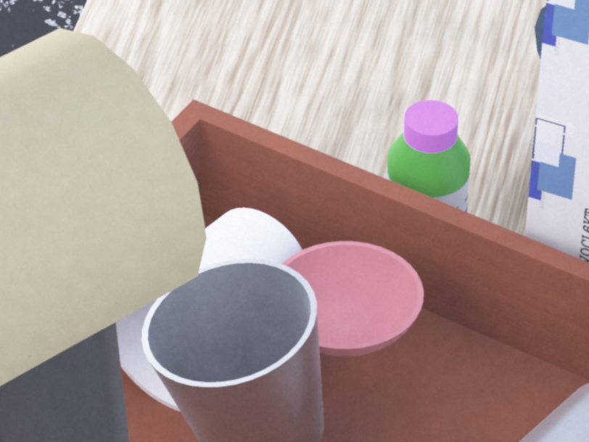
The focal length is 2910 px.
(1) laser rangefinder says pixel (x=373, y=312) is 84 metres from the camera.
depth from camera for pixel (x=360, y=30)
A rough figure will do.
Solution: 1.8 metres.
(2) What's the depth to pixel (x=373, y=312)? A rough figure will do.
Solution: That 84 metres doesn't fit this picture. I'd estimate 1.6 metres.
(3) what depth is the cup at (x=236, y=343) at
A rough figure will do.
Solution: 1.5 metres.
